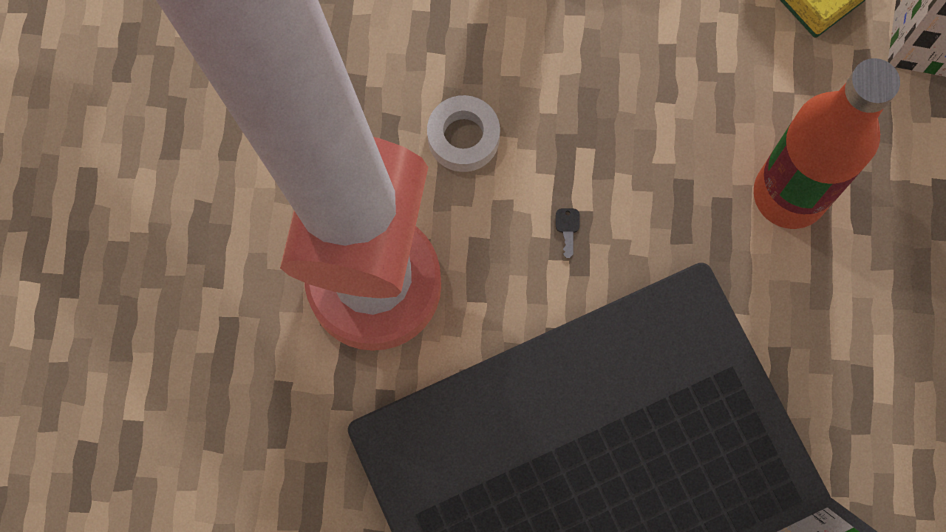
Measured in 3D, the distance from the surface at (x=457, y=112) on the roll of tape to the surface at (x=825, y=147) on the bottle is 29.9cm.
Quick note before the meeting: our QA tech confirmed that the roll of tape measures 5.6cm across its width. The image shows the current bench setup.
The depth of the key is 104.7cm.
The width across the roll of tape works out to 5.6cm.
